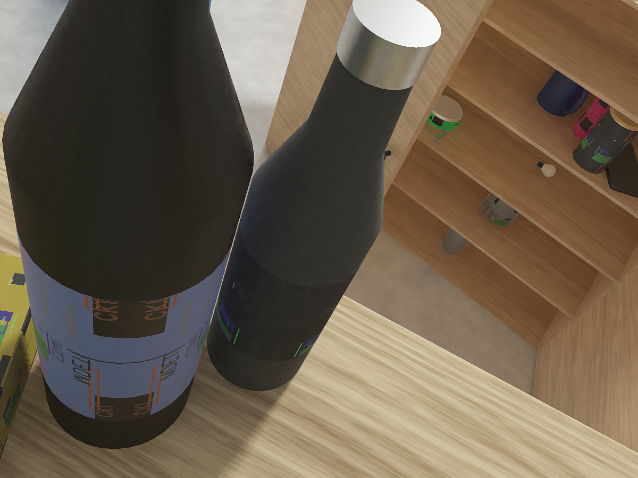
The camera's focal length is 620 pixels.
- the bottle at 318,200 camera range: 23.5 cm
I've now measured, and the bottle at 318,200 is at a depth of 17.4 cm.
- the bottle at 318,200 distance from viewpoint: 17.4 cm
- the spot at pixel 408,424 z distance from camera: 27.3 cm
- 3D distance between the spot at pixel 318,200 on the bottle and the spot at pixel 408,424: 14.2 cm
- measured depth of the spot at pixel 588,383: 87 cm
